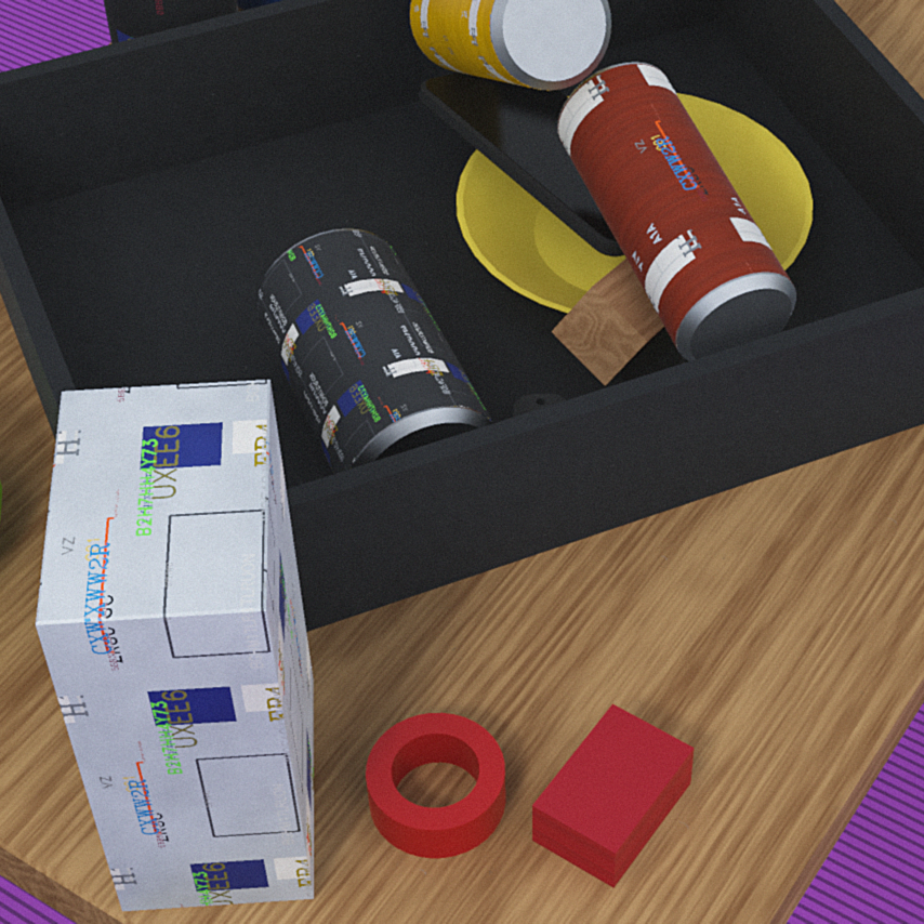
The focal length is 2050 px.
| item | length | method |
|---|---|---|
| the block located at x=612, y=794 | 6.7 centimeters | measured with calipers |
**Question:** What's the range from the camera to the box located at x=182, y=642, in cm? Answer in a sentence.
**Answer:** Seen from the camera, the box located at x=182, y=642 lies at a depth of 70.9 centimetres.

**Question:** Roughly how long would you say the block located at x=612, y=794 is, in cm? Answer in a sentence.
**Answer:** The longest visible dimension of the block located at x=612, y=794 is 6.7 centimetres.

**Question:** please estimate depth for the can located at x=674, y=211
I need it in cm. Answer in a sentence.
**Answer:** The z-distance from the camera to the can located at x=674, y=211 is 95.8 centimetres.

